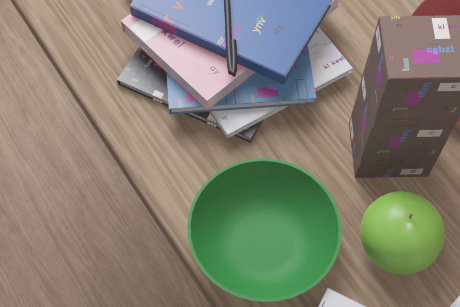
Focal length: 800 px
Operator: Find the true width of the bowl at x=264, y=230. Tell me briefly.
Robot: The width across the bowl at x=264, y=230 works out to 14.5 cm.
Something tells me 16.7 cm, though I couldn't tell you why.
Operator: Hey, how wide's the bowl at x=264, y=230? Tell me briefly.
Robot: The width across the bowl at x=264, y=230 works out to 14.5 cm.
